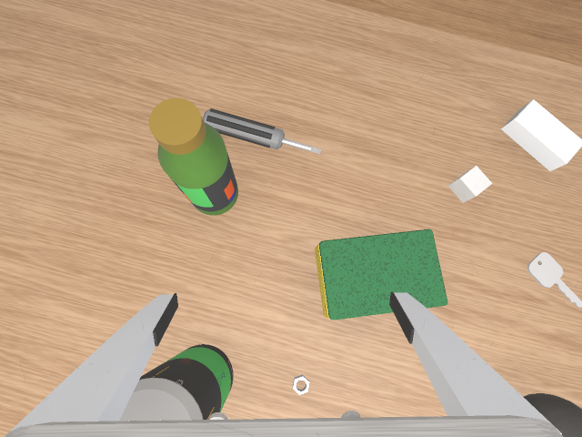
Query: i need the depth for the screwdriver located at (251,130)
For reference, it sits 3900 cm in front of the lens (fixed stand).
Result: 3900 cm can't be right. It looks like about 31.9 cm.
